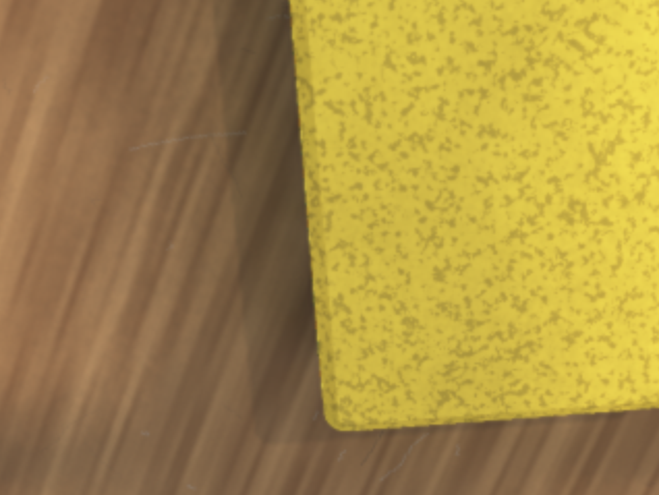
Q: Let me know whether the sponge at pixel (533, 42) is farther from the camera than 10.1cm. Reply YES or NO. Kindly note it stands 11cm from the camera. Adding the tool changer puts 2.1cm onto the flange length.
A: YES
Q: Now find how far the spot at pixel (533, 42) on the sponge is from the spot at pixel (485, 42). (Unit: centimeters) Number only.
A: 0.5
